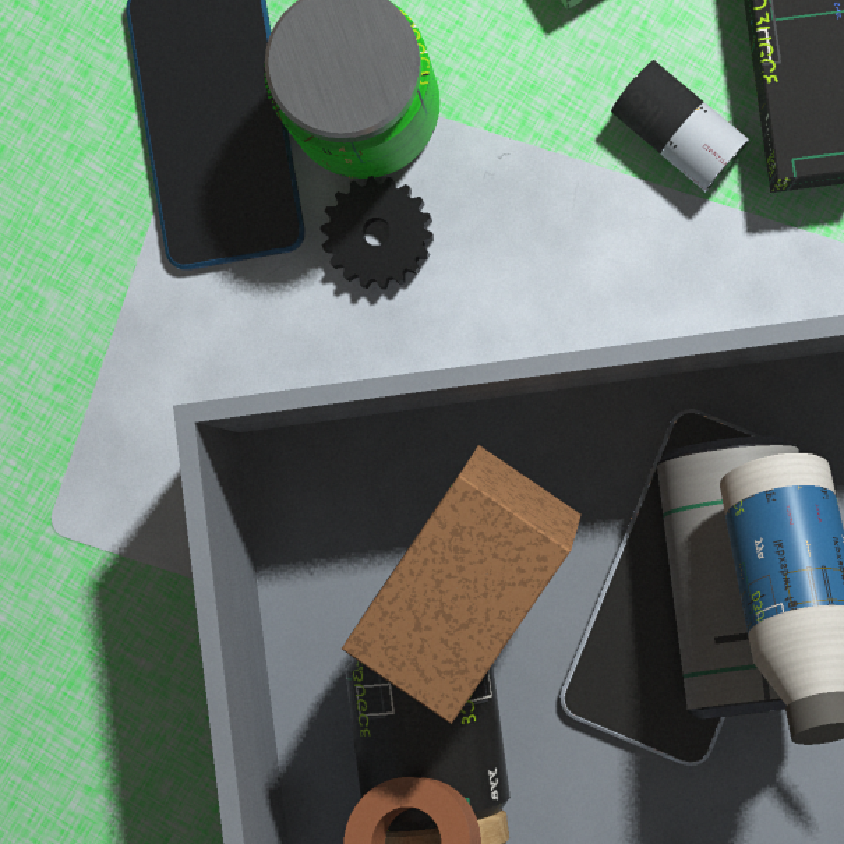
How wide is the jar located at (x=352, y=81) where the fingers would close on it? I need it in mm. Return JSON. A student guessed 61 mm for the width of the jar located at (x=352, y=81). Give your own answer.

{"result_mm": 73}

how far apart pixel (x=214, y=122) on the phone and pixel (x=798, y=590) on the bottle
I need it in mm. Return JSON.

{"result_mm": 377}

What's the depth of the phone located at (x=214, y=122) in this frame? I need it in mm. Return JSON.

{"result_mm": 1005}

